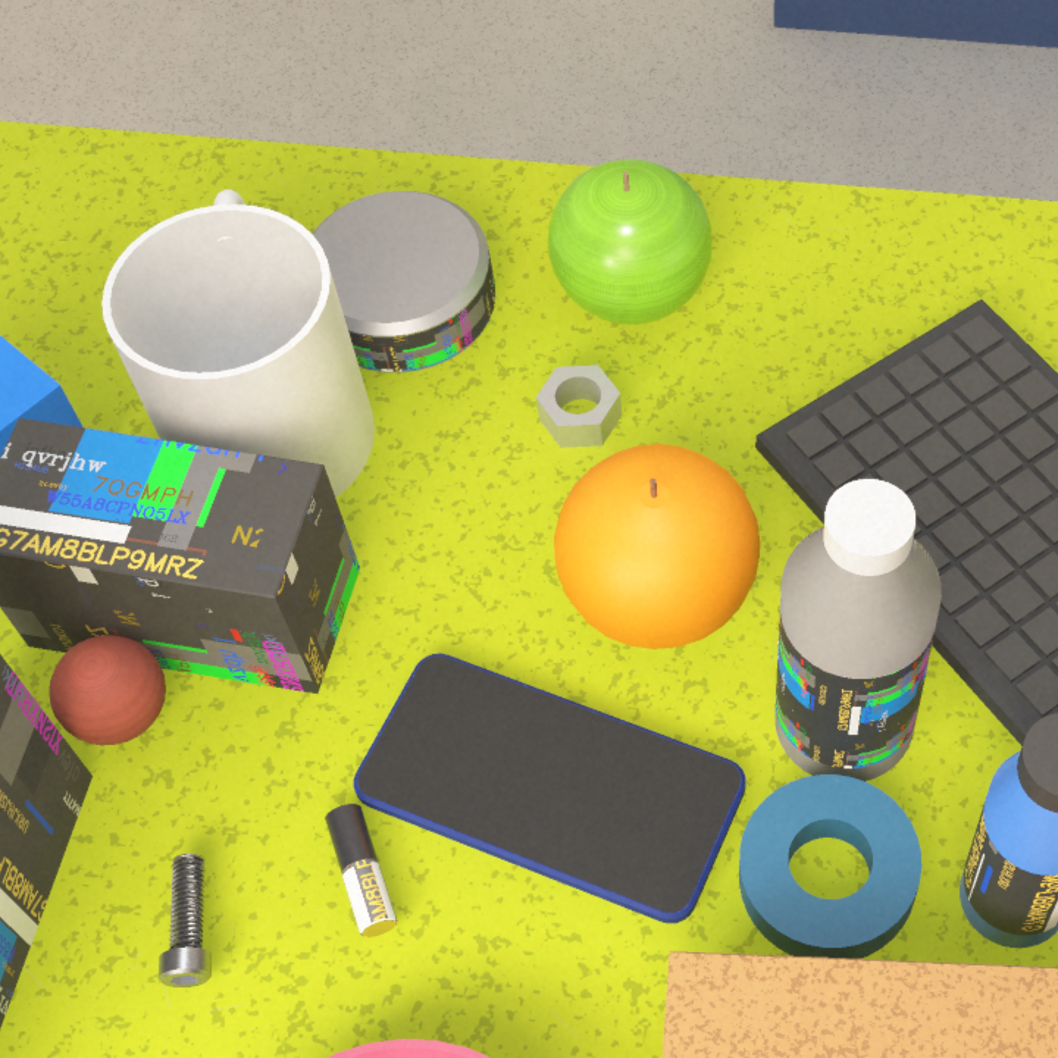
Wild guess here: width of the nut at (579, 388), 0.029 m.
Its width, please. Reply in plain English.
The physical width of the nut at (579, 388) comes out to 0.036 m.
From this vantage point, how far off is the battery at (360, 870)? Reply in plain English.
The z-distance from the camera to the battery at (360, 870) is 0.664 m.
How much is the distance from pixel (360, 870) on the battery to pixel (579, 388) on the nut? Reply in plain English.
The straight-line distance between pixel (360, 870) on the battery and pixel (579, 388) on the nut is 0.239 m.
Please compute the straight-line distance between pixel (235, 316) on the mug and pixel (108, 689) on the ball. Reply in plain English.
The vector from pixel (235, 316) on the mug to pixel (108, 689) on the ball has a length of 0.184 m.
